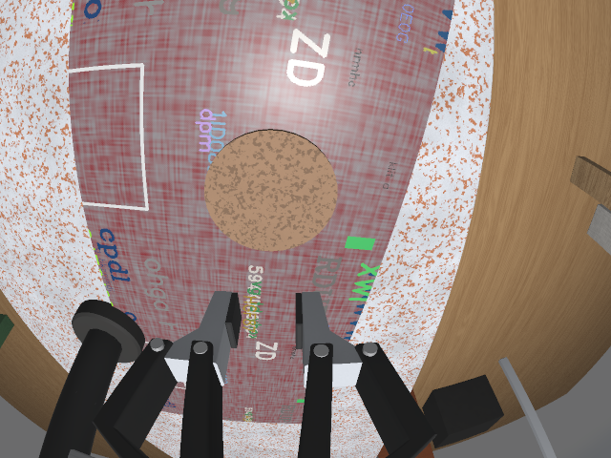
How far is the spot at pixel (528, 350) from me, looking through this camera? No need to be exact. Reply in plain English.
Estimated at 1.8 m.
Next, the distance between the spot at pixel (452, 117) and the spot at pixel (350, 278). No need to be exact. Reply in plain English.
approx 0.16 m
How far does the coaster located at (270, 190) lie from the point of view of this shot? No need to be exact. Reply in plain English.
0.2 m or so.
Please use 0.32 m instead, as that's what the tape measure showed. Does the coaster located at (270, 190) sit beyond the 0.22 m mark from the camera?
yes
